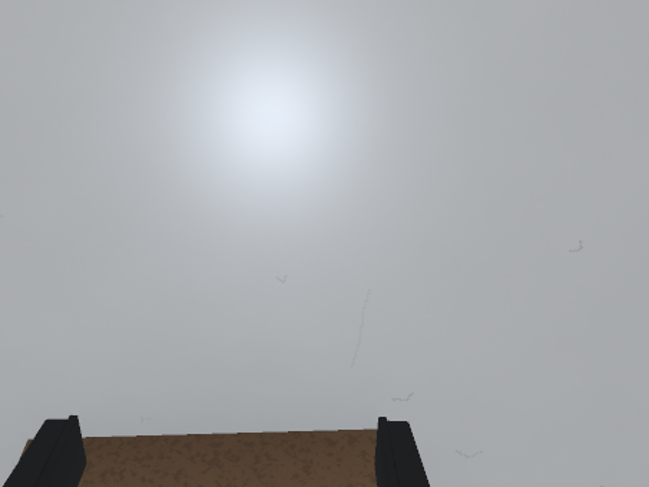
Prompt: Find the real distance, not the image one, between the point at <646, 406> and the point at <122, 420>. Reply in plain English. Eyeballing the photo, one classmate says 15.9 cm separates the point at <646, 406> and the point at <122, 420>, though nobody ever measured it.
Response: I'd say 16.3 cm.

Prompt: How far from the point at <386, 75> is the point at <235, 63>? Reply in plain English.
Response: About 3.4 cm, straight-line.

